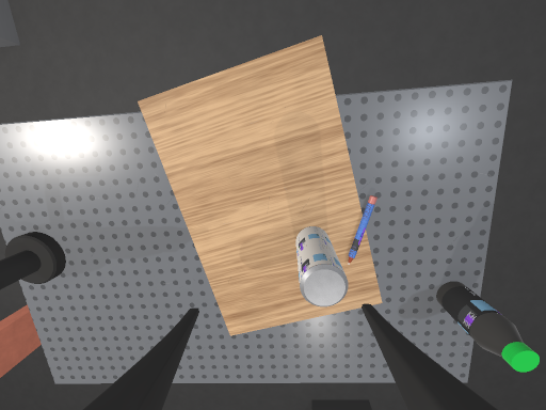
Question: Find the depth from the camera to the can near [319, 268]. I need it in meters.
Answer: 0.262

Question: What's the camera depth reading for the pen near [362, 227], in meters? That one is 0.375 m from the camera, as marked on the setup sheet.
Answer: 0.375

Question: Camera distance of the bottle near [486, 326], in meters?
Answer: 0.313

